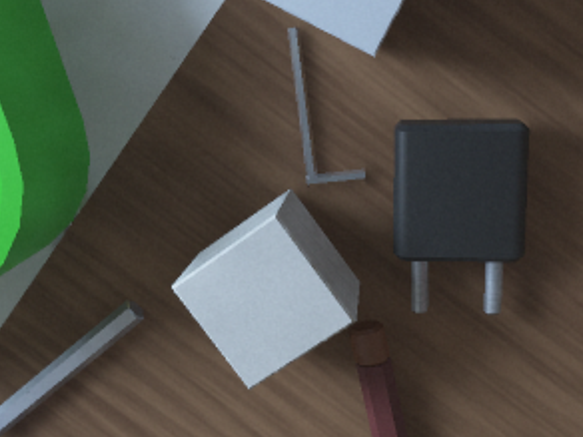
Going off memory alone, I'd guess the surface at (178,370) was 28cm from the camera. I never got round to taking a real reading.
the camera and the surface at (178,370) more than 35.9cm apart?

nope

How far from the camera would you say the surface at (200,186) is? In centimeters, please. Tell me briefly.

Somewhere near 22.4cm.

